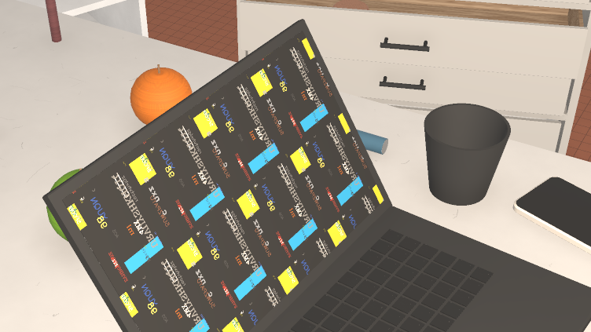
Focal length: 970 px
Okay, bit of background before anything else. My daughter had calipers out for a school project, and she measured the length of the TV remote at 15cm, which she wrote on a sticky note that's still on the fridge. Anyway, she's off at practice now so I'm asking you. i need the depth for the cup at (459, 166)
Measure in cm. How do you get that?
Physical span: about 10.5 cm
Opposite edges: (467, 103), (467, 205)
Apparent span = 205 - 103 = 102 px
Distance = focal length * physical span / apparent span = 970 * 10.5 / 102 = 99.9 cm
